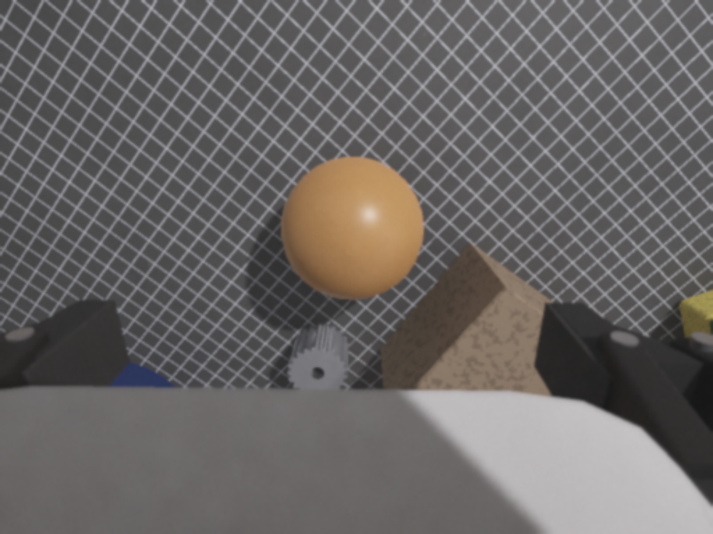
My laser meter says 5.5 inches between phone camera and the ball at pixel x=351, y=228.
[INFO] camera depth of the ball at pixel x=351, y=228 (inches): 5.5
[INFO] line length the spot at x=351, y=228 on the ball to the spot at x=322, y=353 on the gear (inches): 3
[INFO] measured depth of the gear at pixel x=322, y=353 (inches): 7.6
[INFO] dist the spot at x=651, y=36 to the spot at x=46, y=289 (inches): 11.3
